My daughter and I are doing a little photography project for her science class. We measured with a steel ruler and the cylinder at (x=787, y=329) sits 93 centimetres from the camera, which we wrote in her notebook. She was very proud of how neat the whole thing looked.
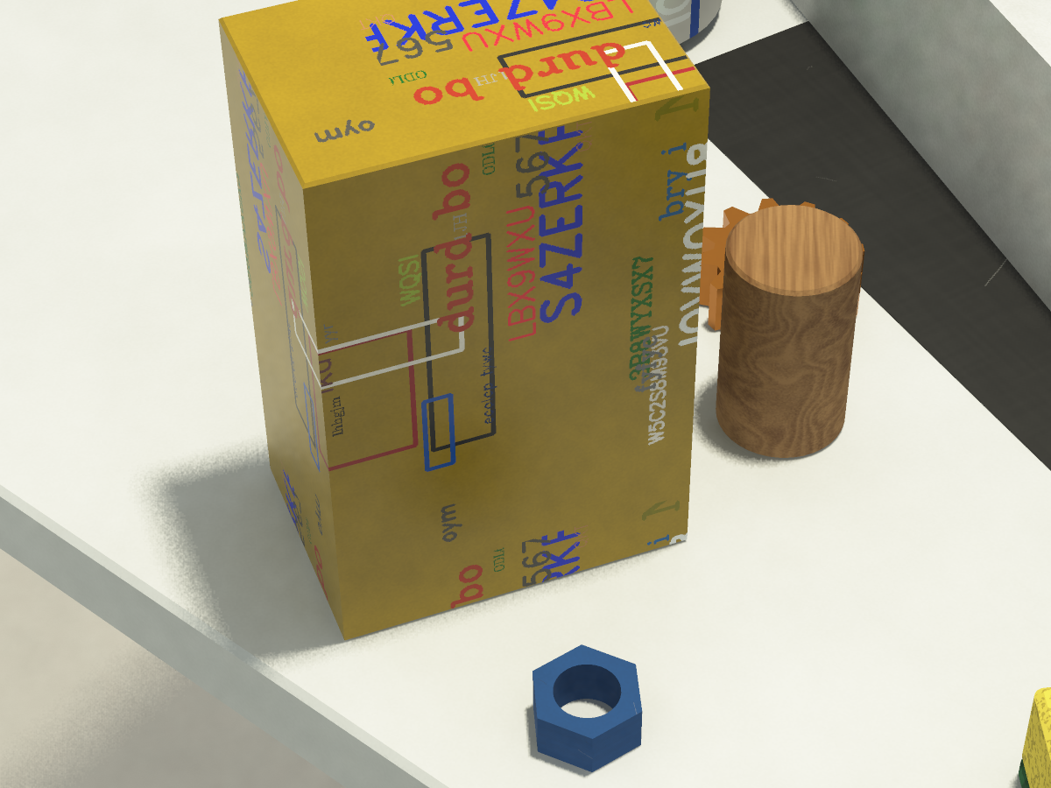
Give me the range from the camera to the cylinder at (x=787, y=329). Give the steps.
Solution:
Depth = 93.0 cm (from the question)
There's nothing to calculate: the depth is 93.0 cm.
